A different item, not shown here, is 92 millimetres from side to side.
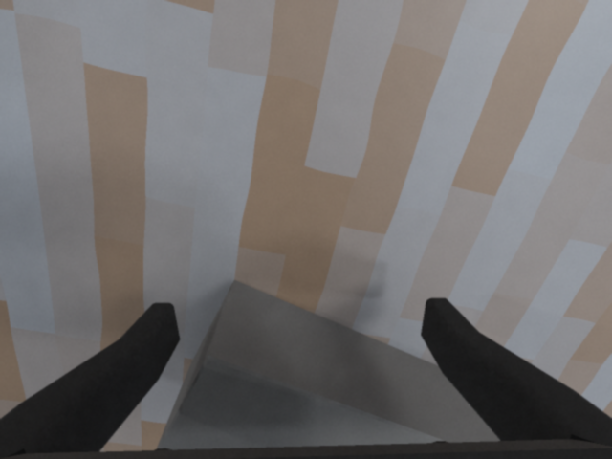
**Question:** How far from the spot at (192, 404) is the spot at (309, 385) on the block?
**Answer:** 33 millimetres

